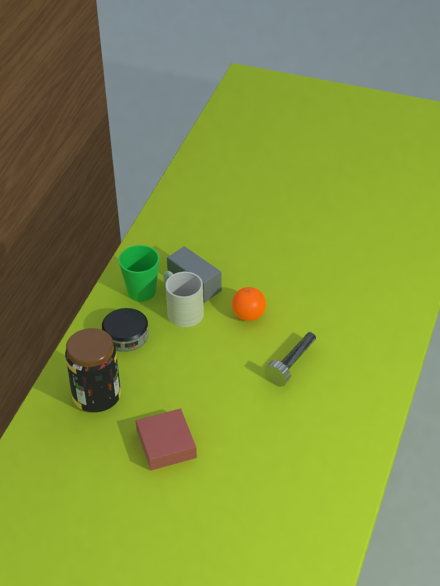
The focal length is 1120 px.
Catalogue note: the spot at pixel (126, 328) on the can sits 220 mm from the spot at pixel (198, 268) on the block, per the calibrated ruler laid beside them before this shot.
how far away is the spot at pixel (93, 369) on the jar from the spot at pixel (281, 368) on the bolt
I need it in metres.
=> 0.38 m
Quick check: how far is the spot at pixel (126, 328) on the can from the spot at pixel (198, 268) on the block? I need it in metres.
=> 0.22 m
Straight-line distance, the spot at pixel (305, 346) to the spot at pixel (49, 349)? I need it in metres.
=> 1.31 m
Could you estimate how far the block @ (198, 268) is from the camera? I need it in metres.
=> 2.47 m
